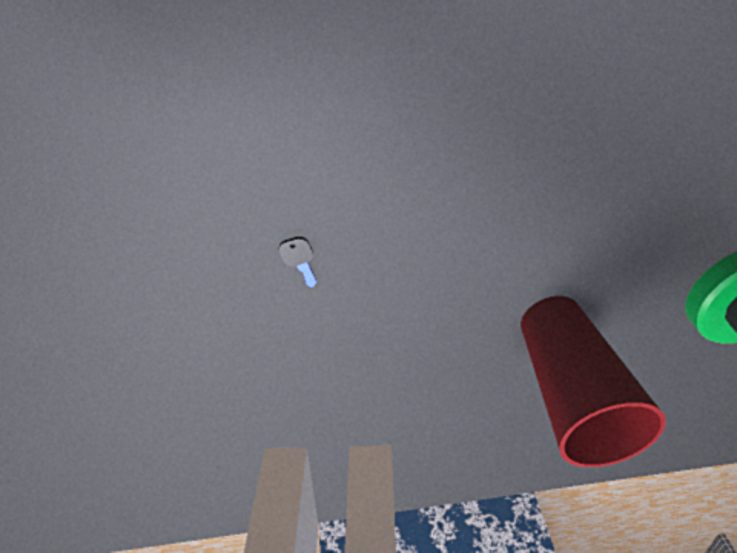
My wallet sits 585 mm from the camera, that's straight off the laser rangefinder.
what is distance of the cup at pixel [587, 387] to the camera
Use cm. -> Approx. 35.1 centimeters.
